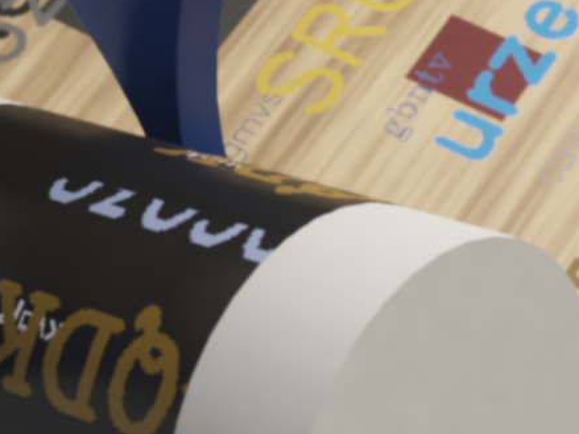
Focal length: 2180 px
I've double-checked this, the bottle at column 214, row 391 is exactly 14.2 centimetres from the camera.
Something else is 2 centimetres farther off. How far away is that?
16.2 centimetres
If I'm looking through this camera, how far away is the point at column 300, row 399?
approximately 13.8 centimetres
